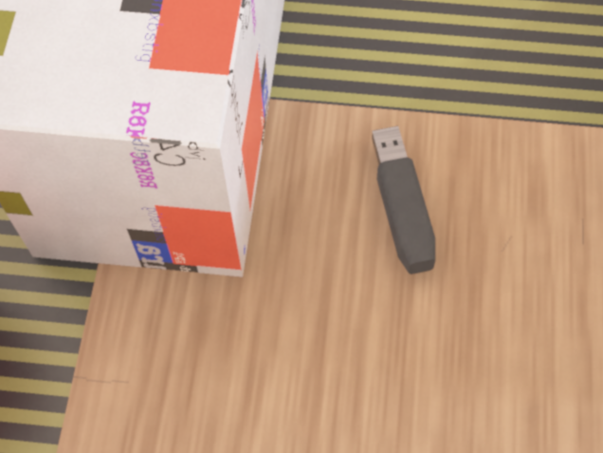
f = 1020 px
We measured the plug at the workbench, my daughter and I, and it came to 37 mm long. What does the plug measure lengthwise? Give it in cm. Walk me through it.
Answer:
Real size = 3.7 cm (given)
No estimate is needed, so the answer is 3.7 cm.
